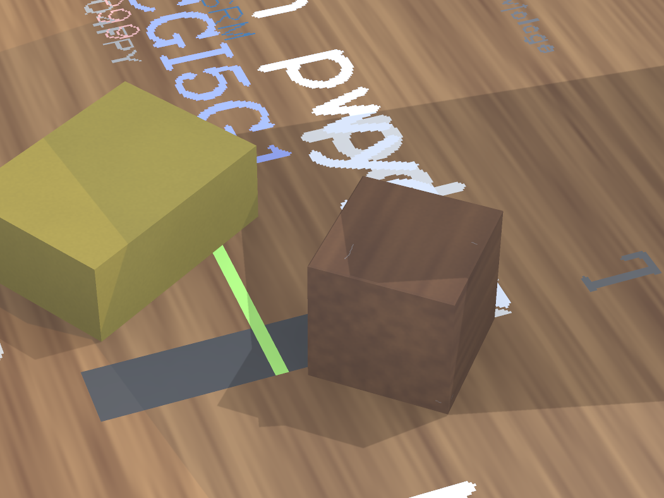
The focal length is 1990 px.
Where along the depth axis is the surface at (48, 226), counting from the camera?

It's about 41.5 centimetres away.

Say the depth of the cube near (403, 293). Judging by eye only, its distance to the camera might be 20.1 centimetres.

Around 38.5 centimetres.

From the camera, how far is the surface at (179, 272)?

Its depth is about 43.2 centimetres.

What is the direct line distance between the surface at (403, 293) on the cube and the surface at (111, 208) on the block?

Somewhere around 7.1 centimetres.

